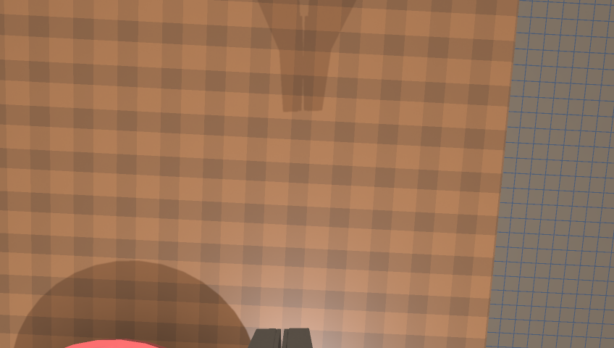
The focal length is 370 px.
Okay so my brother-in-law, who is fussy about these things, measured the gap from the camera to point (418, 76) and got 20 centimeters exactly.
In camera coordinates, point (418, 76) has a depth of 20 centimeters.
